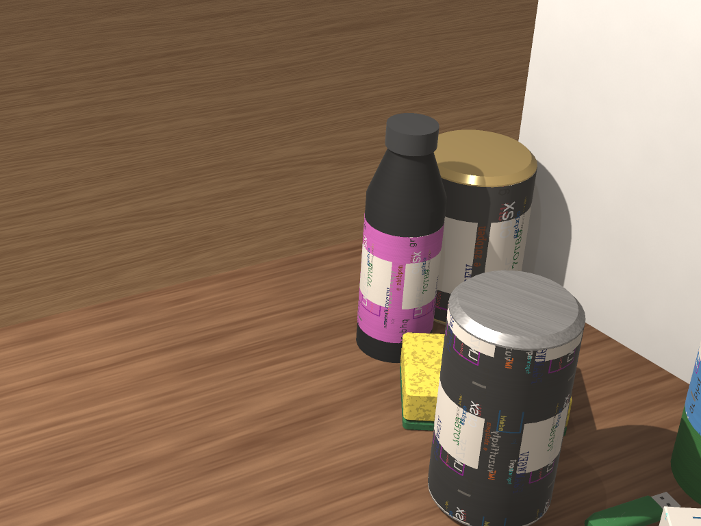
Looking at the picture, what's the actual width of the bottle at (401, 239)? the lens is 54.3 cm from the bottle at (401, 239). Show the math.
Depth ≈ 54.3 cm (given)
Endpoints: (363, 234), (441, 241)
Size in the image = √((441 - 363)² + (241 - 234)²) = 78 px
Focal length ≈ 1180 px
Real size = depth · size in the image / focal length = 54.3 · 78 / 1180 = 3.6 cm
